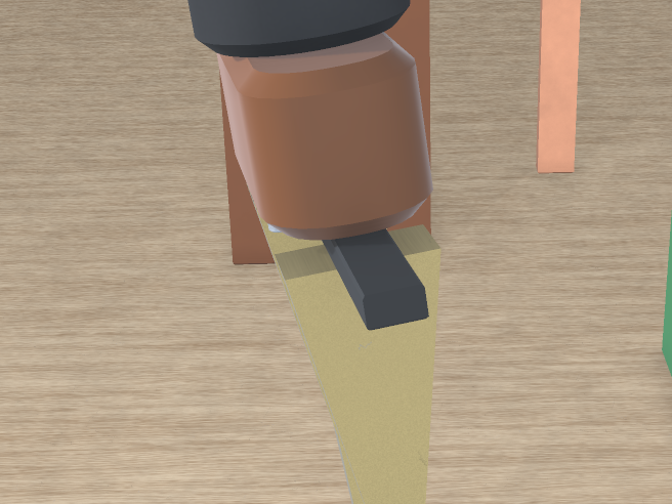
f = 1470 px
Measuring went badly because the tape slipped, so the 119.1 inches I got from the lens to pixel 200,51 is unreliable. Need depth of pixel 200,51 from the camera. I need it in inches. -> ~163.1 inches.
